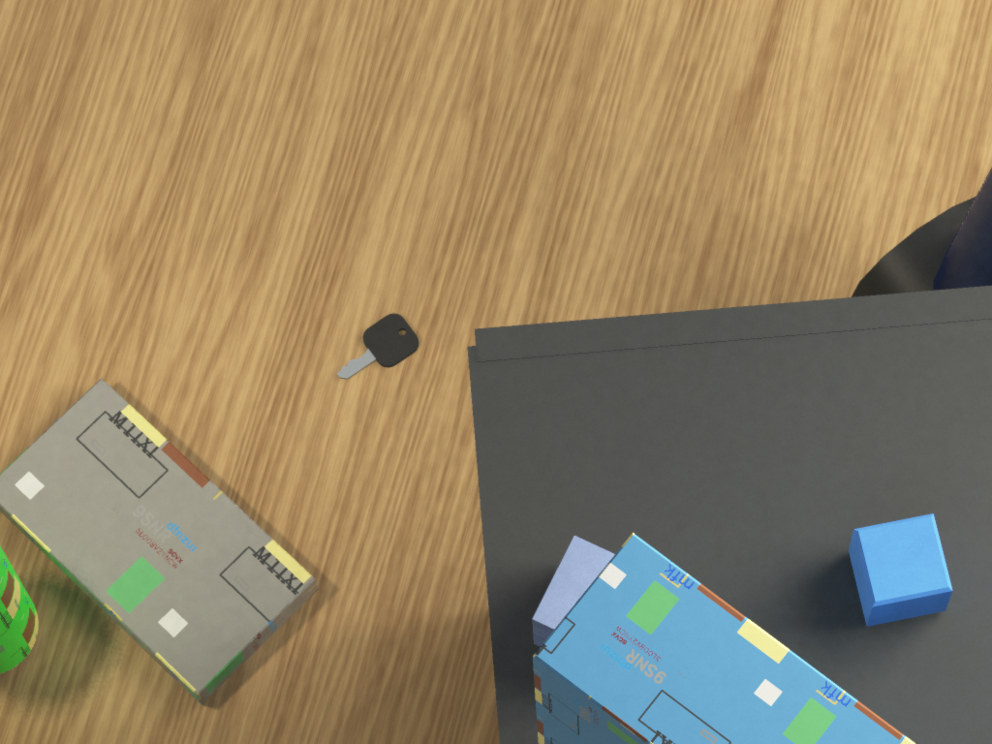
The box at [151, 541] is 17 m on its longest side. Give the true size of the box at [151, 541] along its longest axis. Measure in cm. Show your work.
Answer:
17 m can't be right, so I'll go by the picture.
Distance from the camera ~ 181.1 cm
Edge pixels: (42, 434), (261, 644)
Span in pixels = sqrt((261 - 42)**2 + (644 - 434)**2) = 303 px
Focal length ~ 3440 px
Actual span = distance from the camera * span in pixels / focal length = 181.1 * 303 / 3440 = 16.0 cm
